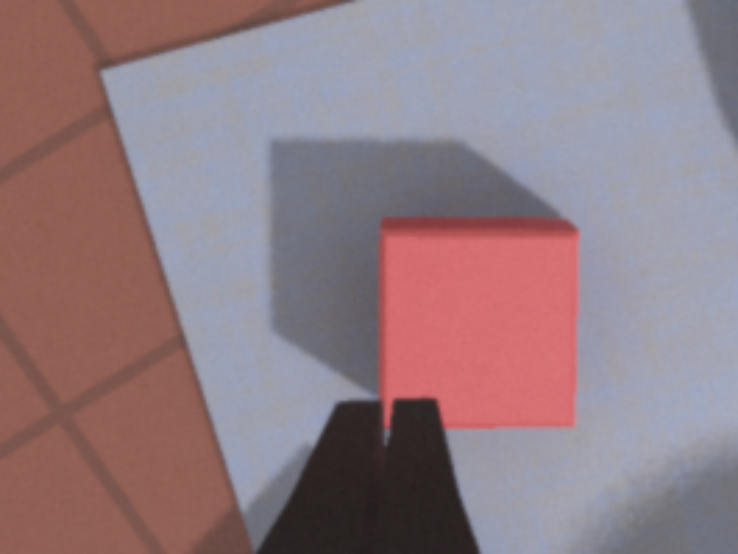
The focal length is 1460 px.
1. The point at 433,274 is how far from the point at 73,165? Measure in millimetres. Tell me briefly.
Around 63 mm.
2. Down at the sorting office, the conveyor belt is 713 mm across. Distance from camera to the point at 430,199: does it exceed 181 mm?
Yes.
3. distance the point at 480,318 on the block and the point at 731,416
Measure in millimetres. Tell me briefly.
Around 52 mm.
